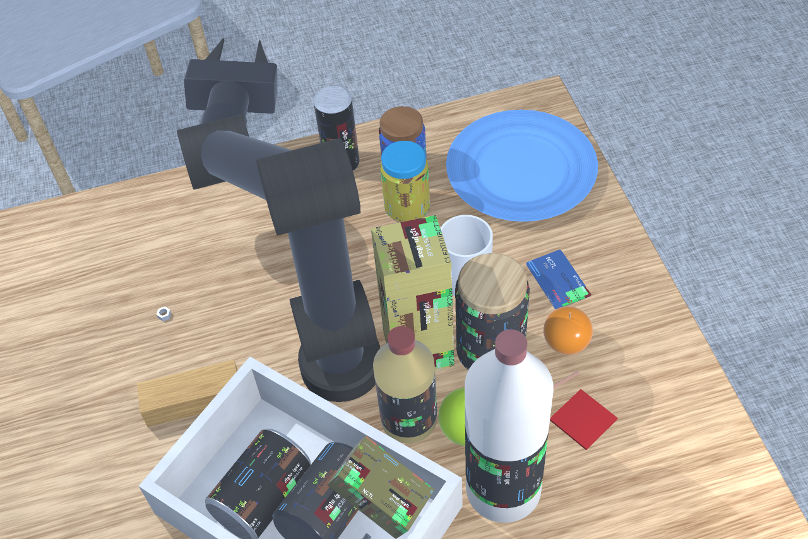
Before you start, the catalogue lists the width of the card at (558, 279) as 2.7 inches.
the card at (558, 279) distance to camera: 71.9 inches
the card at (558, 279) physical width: 2.7 inches
